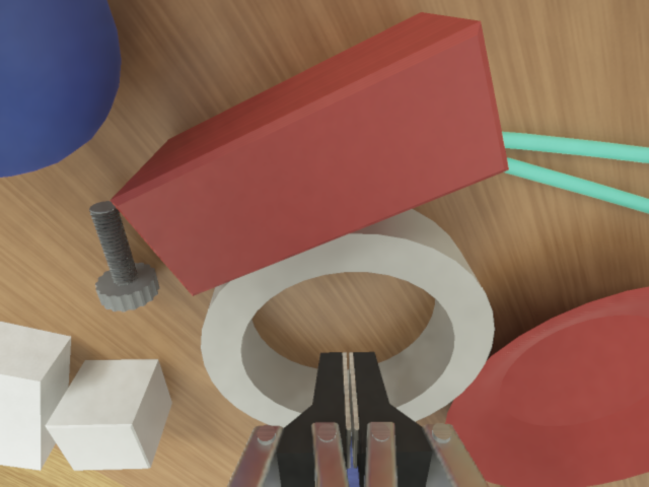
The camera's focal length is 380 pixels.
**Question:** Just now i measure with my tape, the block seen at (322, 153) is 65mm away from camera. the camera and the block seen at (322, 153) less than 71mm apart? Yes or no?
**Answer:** Yes

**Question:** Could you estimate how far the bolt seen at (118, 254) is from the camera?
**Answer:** About 106mm

